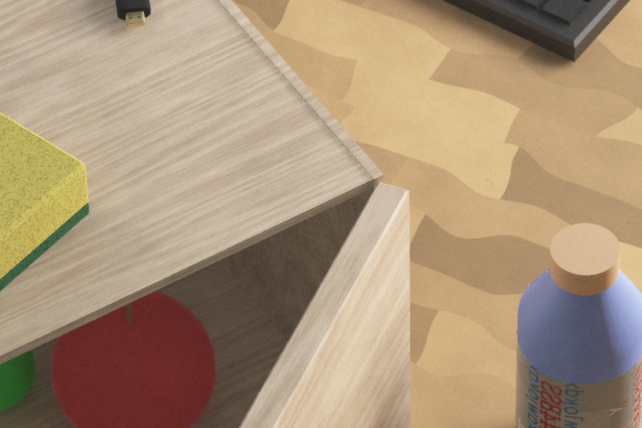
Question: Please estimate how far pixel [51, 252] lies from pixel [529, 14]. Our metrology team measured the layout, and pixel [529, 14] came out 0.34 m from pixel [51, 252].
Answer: 0.34 m.

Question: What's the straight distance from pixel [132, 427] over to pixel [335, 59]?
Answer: 0.24 m.

